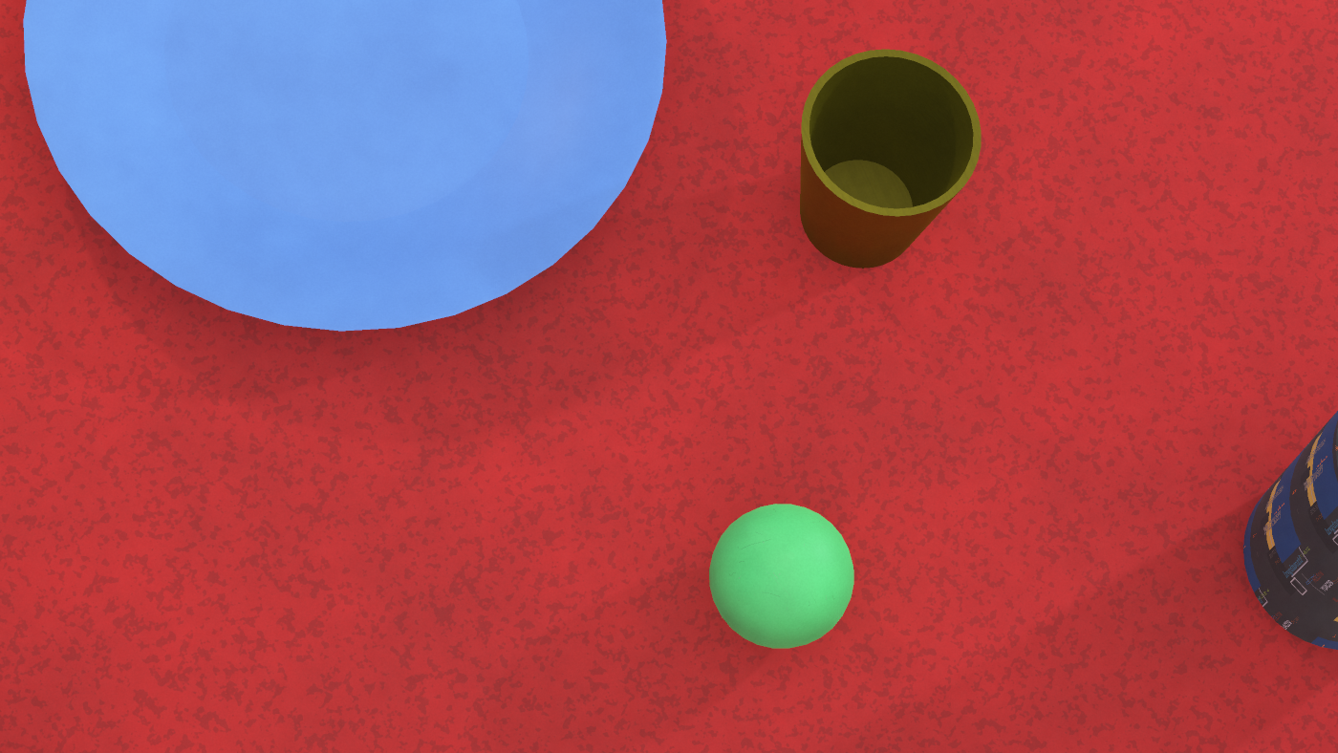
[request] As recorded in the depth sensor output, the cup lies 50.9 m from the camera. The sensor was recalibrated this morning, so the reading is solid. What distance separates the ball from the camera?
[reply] About 46.8 in.
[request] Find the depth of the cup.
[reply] Roughly 50.9 in. The 50.9 m figure must have the wrong number or unit.
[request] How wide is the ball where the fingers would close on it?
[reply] About 2 in.
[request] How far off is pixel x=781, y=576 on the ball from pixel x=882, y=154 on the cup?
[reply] About 7.7 in.
